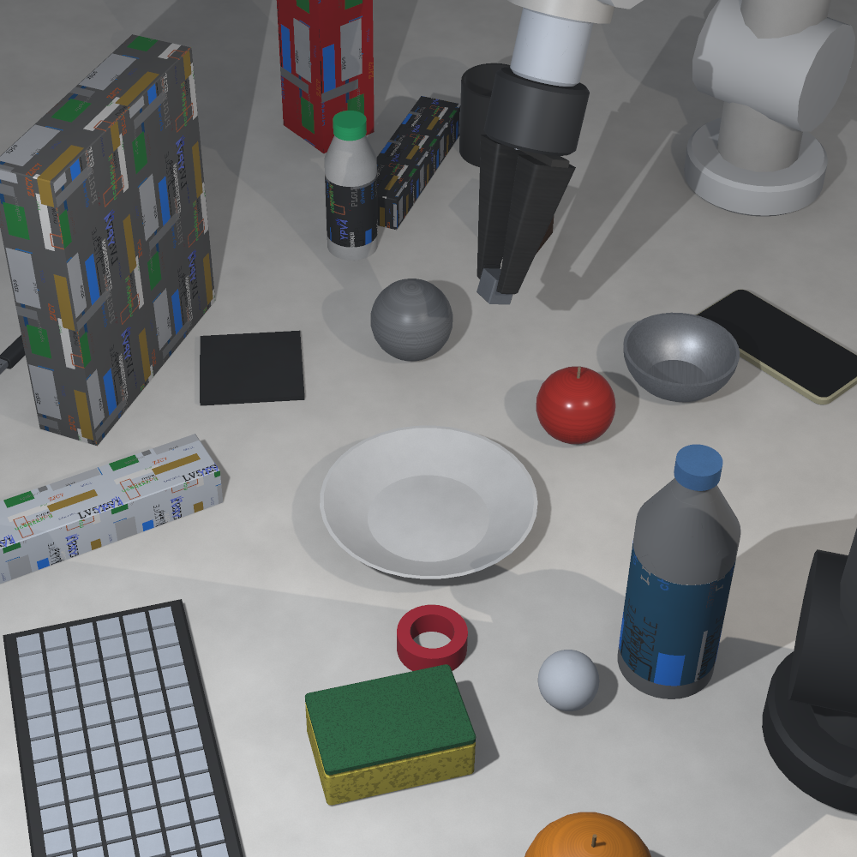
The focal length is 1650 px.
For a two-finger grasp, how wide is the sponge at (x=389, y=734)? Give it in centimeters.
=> 7.6
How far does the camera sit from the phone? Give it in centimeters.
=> 144.7
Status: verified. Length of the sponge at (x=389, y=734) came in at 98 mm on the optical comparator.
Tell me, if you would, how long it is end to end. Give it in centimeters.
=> 9.8
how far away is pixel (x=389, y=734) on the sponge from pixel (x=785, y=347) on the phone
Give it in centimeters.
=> 51.7
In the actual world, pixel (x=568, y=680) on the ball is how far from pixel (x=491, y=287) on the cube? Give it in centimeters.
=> 31.1
